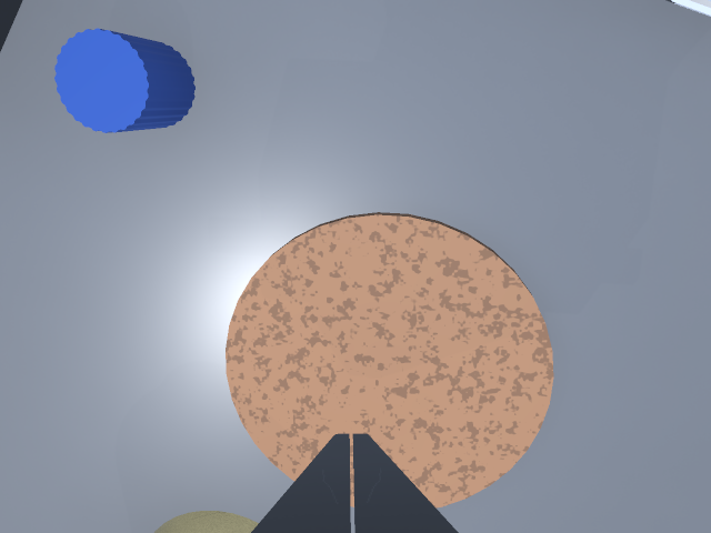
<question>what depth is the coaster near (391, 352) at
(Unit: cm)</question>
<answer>17.2</answer>
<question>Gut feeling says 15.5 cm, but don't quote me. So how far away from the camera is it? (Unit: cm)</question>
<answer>17.2</answer>
